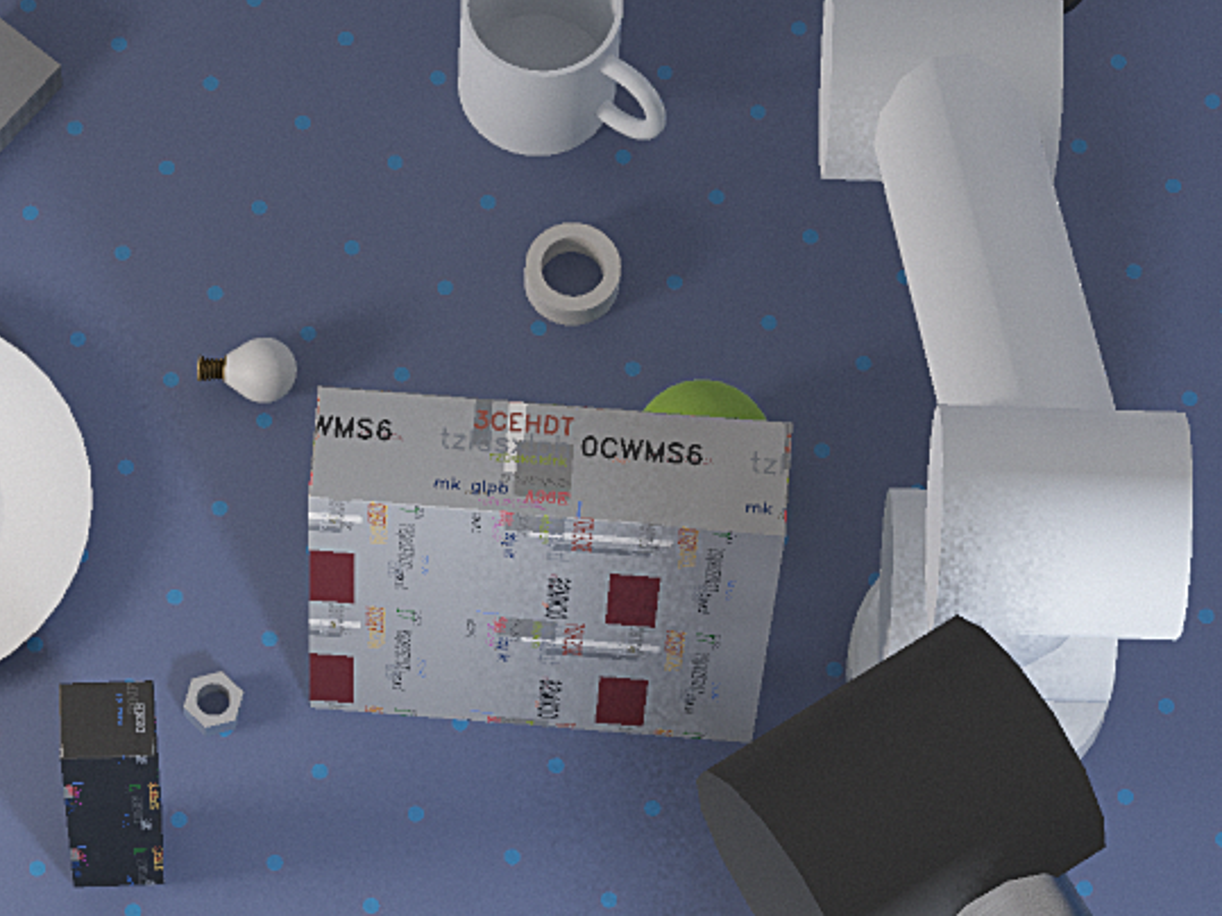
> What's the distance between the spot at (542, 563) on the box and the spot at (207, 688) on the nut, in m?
Around 0.27 m
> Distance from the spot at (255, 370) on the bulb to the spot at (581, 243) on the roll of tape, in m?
Around 0.18 m
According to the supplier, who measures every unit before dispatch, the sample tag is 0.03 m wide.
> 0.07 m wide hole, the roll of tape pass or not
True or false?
True
